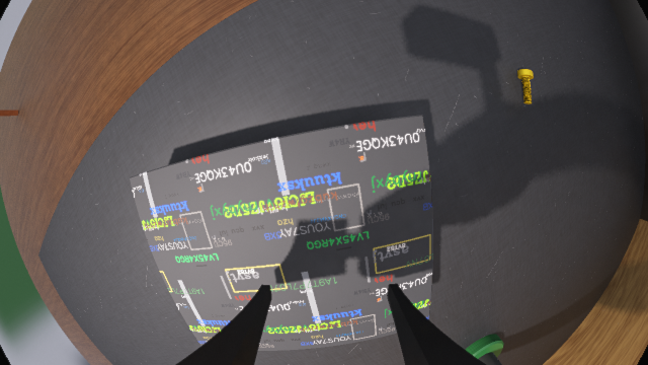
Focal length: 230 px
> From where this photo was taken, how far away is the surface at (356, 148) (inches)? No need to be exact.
5
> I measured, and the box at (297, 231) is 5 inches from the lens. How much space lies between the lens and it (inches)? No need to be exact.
5
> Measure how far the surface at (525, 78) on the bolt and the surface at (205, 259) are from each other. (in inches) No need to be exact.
13
